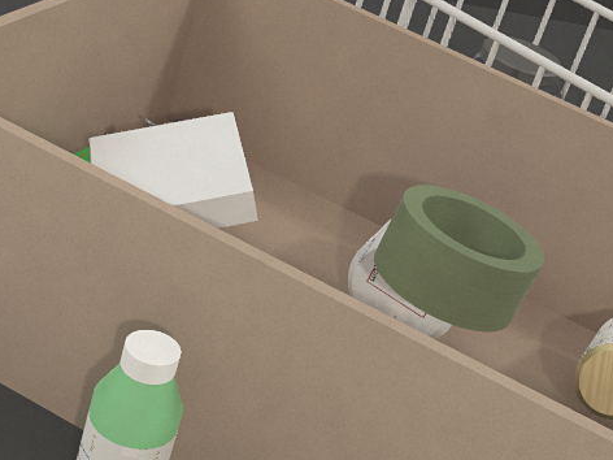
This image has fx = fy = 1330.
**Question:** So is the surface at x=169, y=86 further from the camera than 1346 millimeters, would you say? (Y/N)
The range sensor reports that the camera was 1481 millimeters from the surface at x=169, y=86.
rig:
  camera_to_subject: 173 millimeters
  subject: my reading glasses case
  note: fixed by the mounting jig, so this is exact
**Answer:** Y.

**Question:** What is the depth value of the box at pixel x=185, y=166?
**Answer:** 1159 millimeters.

